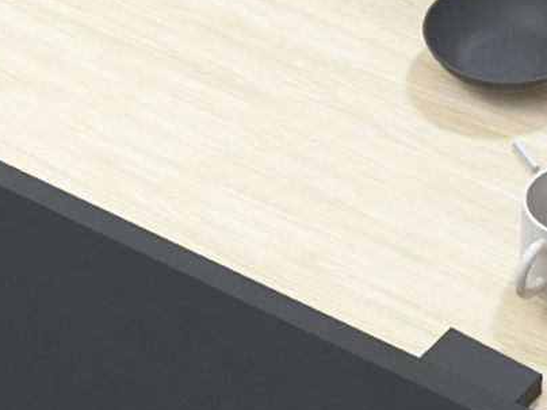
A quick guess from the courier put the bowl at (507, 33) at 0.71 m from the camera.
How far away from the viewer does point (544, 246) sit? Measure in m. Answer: 2.16 m
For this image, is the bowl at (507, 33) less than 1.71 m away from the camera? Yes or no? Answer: no
